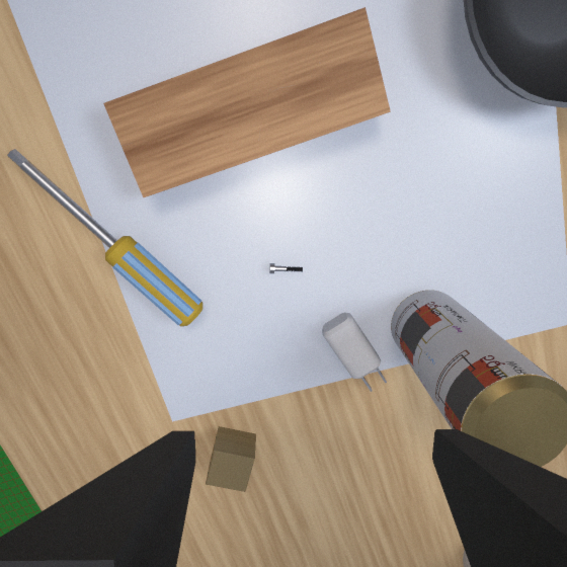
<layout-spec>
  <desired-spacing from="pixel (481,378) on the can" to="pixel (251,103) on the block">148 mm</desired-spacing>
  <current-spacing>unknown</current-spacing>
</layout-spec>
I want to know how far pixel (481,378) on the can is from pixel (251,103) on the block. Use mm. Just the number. 190
